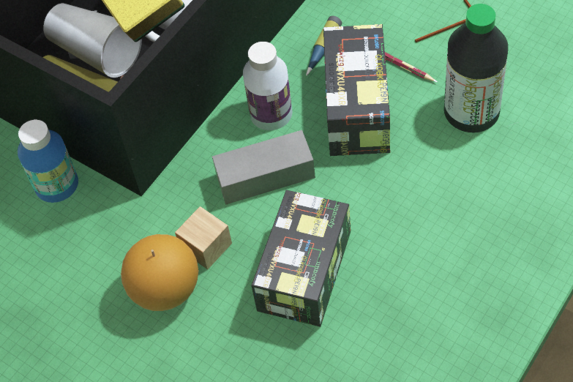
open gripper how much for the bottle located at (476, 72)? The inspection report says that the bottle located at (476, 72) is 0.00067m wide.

I think there's been a mix-up: it looks like 0.06m, not 0.00067m.

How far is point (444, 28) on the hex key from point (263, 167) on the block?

It comes to 0.3m.

